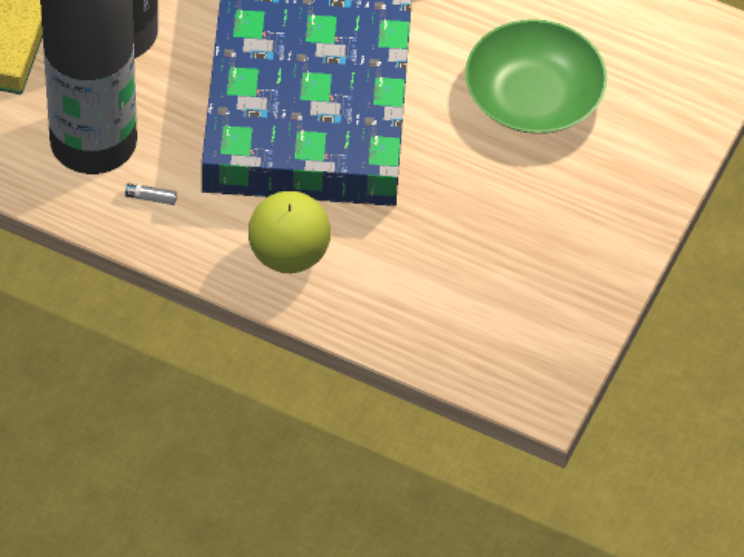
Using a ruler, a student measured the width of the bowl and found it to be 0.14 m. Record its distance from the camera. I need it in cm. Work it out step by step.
Physical span = 14.0 cm (from the question)
Opposite edges: (466, 77), (605, 77)
Apparent span = 605 - 466 = 139 px
Focal length ≈ 3780 px
Depth = focal length * physical span / apparent span = 3780 * 14.0 / 139 = 380.7 cm
